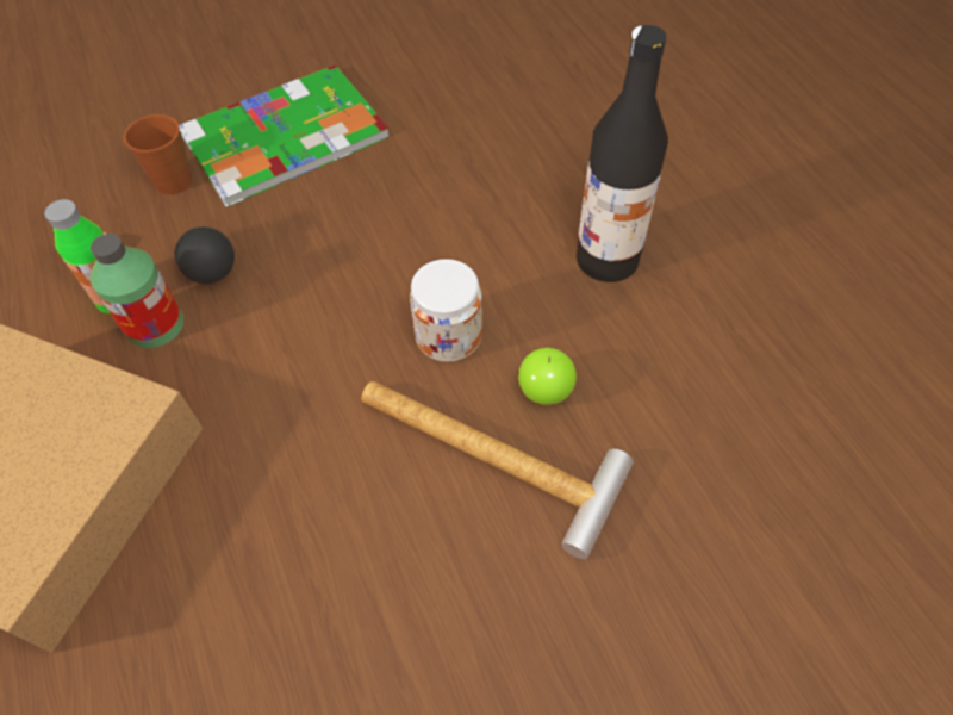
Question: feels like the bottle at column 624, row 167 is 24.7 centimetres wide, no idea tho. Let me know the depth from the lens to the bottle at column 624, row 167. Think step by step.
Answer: Actual size ≈ 7.3 cm
Edge pixels: (591, 145), (663, 161)
Apparent size = √((663 − 591)² + (161 − 145)²) = 74 px
Focal length ≈ 780 px
Distance = focal length × actual size ÷ apparent size = 780 × 7.3 ÷ 74 = 76.9 cm
